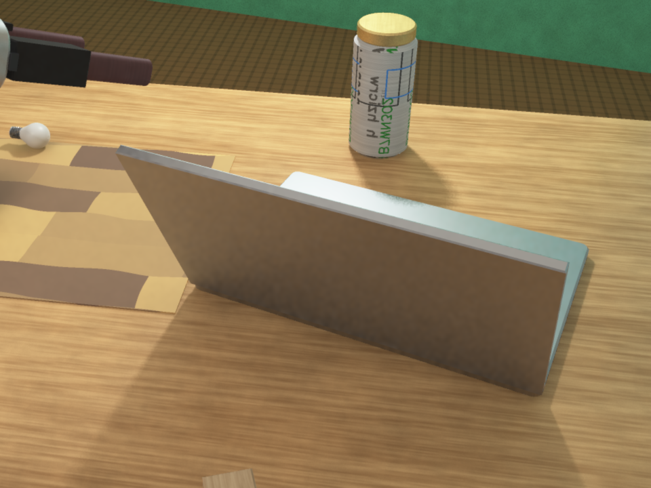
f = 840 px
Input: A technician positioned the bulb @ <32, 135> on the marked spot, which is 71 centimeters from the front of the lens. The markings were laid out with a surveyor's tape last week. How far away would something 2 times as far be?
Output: 142 centimeters.
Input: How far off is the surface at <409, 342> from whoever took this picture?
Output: Around 50.9 centimeters.
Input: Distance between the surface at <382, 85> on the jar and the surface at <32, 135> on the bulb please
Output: Around 30 centimeters.
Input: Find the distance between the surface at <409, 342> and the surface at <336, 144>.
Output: Around 28.4 centimeters.
